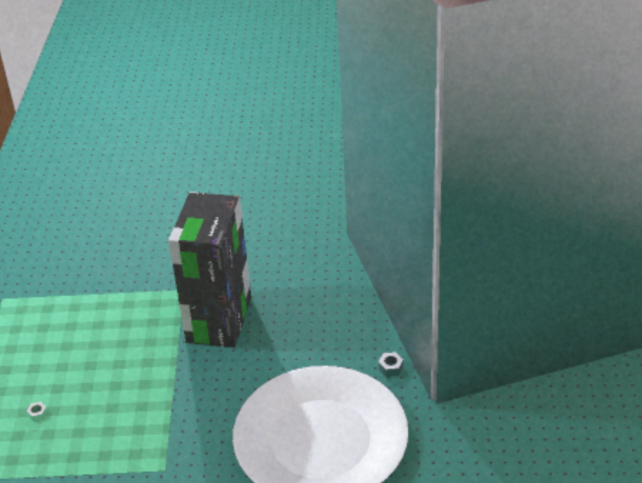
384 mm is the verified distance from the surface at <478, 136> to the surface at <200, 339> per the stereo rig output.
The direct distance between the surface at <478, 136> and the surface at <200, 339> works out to 384 mm.
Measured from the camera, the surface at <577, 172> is 920 mm away.
